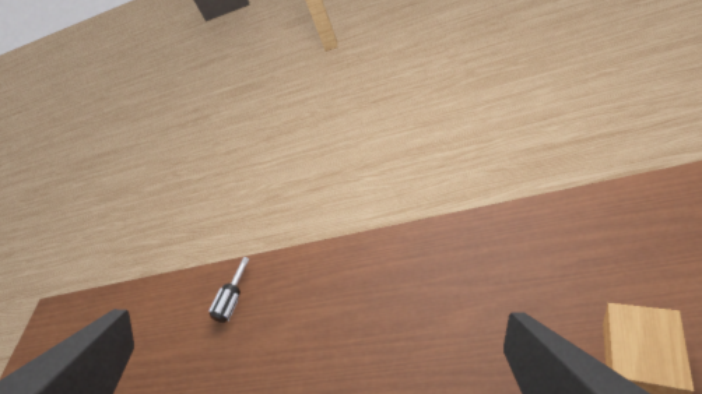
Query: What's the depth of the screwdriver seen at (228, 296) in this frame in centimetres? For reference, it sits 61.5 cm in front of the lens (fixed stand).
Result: According to the information above, 61.5 cm.
